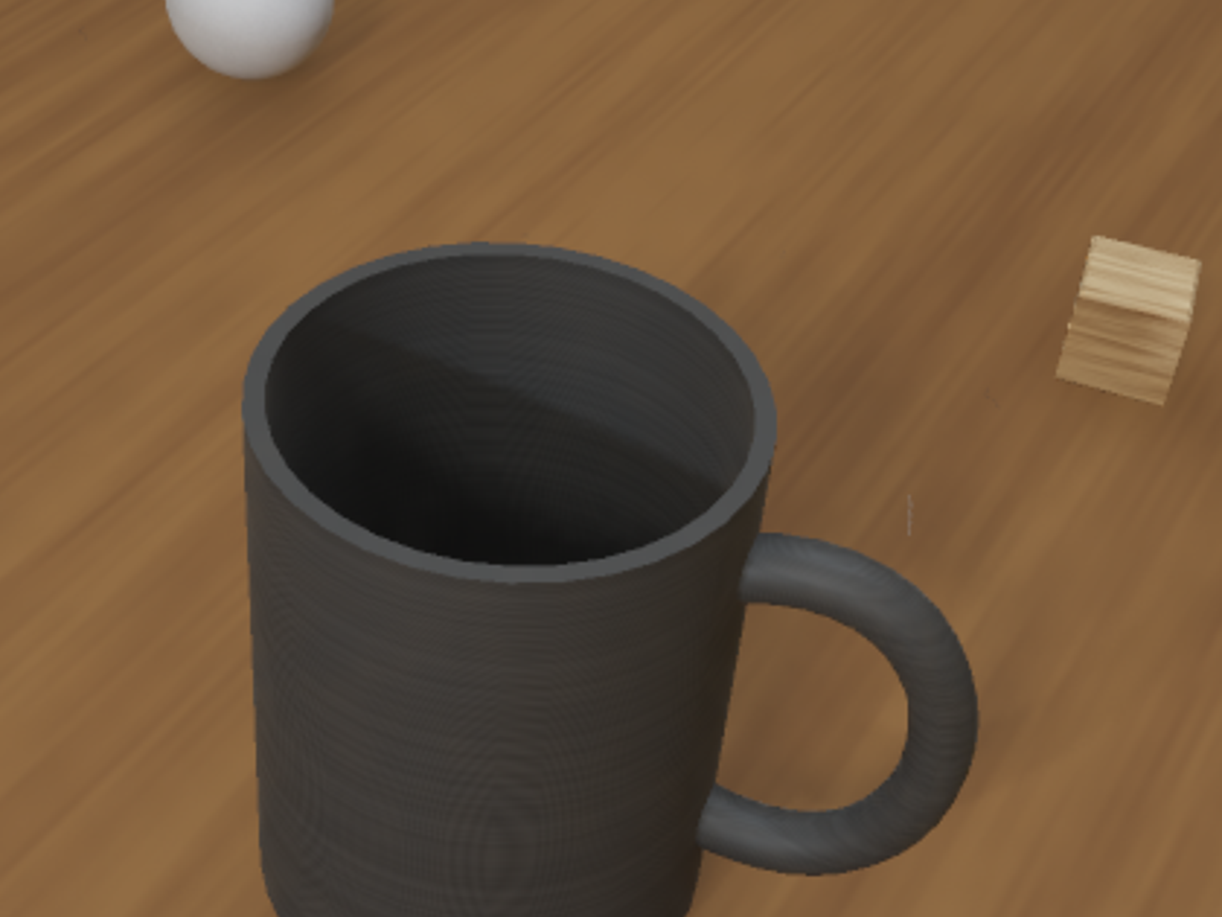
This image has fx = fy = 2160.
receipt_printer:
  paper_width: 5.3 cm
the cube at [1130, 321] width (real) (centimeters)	2.3
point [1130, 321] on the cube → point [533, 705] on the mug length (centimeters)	21.3
